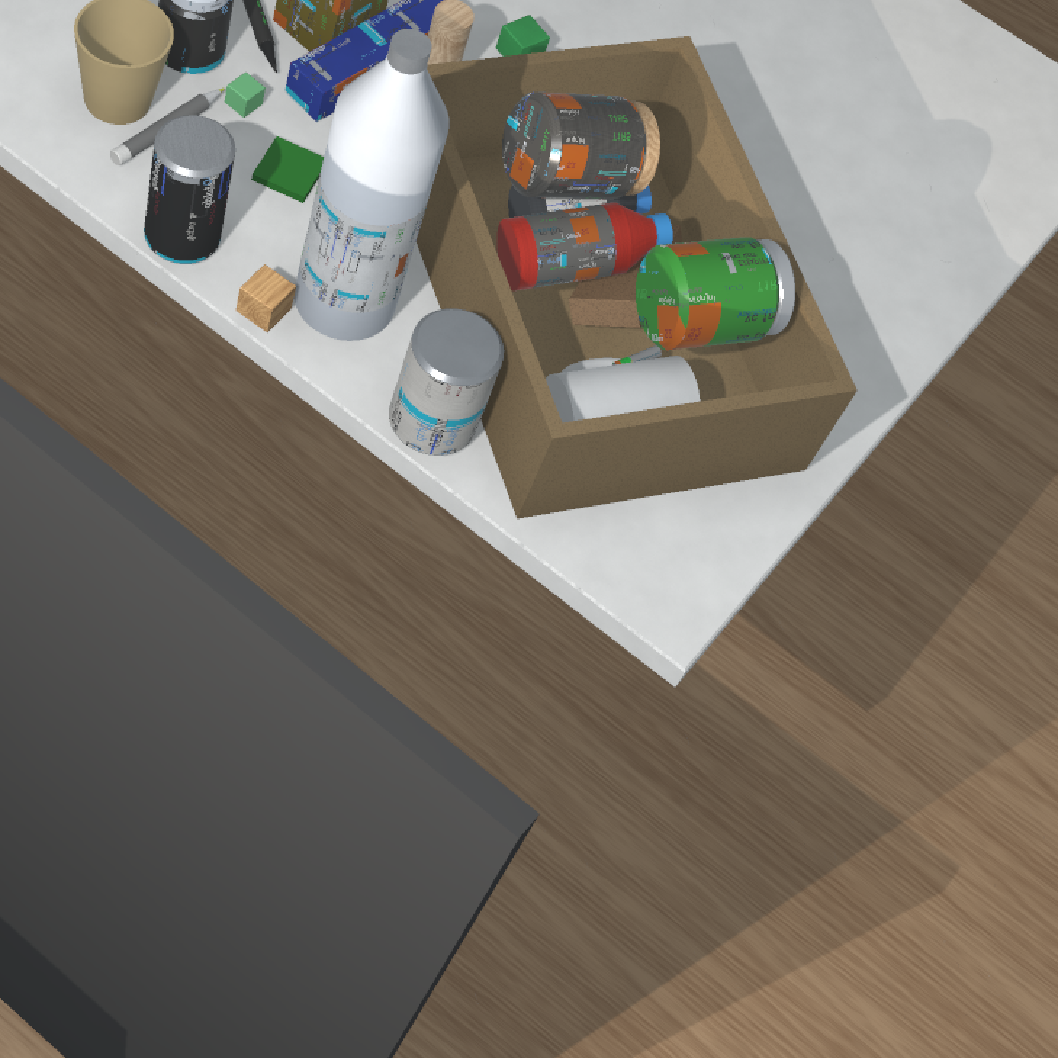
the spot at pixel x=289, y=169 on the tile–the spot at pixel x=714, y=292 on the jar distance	41 centimetres
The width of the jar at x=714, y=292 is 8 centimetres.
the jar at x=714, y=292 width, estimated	8 centimetres
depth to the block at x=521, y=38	191 centimetres
